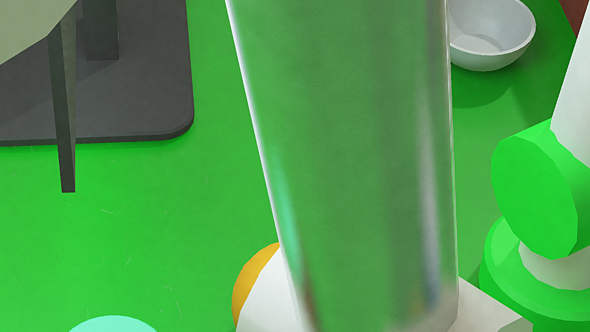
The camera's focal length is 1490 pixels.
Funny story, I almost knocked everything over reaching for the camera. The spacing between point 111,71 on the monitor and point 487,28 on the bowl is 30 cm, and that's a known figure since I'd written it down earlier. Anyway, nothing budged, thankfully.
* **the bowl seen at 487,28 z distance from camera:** 118.4 cm
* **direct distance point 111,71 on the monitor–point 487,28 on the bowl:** 30 cm
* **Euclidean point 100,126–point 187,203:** 9.3 cm
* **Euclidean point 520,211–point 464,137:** 18.8 cm
